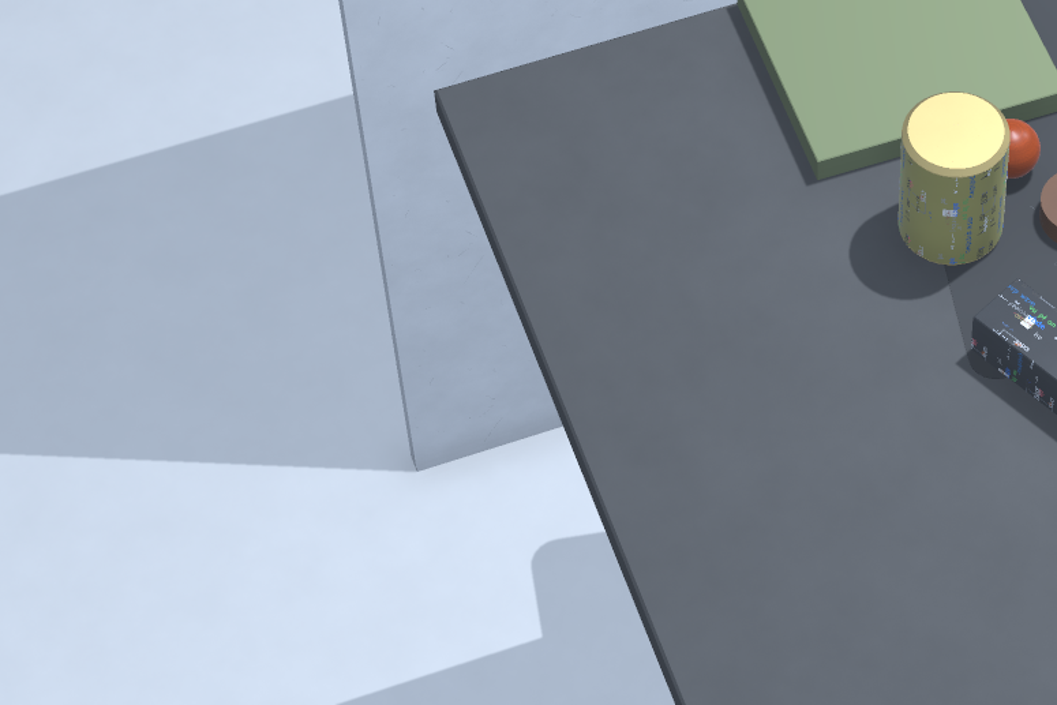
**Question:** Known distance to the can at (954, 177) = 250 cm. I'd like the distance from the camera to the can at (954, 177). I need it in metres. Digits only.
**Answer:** 2.5

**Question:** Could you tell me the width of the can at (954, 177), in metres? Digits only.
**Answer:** 0.07

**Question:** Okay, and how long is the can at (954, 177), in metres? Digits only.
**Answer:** 0.13

